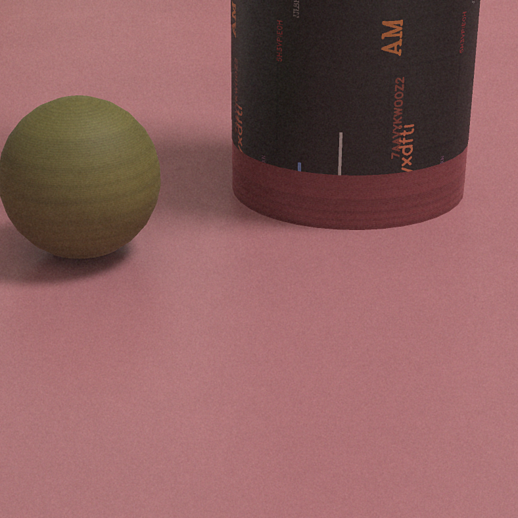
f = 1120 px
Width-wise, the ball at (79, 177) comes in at 0.038 m.
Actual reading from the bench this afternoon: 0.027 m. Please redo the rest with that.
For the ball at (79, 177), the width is 0.027 m.
